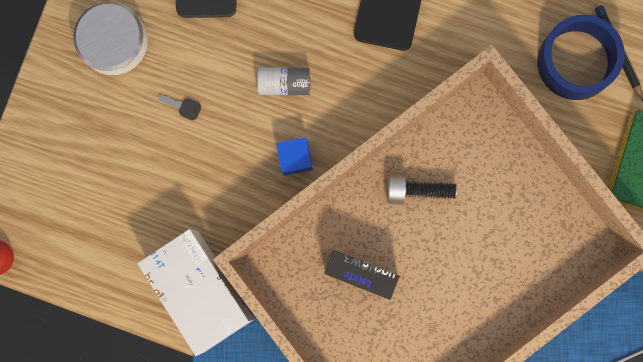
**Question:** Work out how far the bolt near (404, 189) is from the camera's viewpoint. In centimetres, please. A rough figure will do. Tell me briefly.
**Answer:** 120 centimeters.

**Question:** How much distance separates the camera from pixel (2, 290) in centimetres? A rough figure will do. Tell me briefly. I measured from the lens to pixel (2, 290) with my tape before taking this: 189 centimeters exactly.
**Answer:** It's 189 centimeters away.

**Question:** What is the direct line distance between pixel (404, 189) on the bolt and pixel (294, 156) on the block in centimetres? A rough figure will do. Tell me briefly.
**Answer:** 13 centimeters

